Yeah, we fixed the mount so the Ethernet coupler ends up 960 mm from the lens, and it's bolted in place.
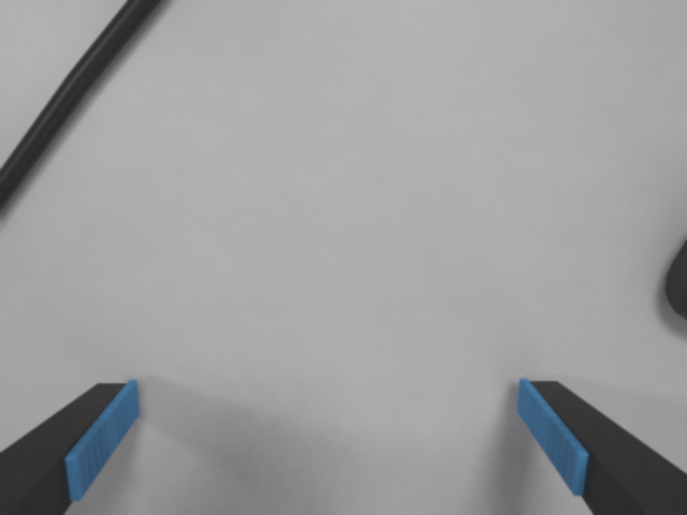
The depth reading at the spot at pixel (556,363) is 125 mm.
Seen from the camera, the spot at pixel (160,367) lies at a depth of 123 mm.
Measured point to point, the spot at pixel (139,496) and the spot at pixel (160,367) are 34 mm apart.
